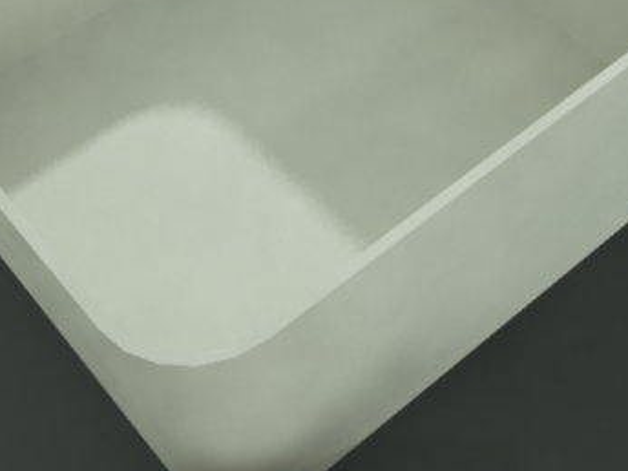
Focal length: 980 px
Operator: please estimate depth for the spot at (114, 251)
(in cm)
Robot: 26.1 centimetres
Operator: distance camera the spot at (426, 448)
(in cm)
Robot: 22.8 centimetres
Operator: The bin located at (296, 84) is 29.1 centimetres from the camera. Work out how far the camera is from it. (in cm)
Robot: 29.1 centimetres
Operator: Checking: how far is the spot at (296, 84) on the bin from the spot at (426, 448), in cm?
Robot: 11.7 centimetres
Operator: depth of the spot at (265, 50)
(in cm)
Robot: 30 centimetres
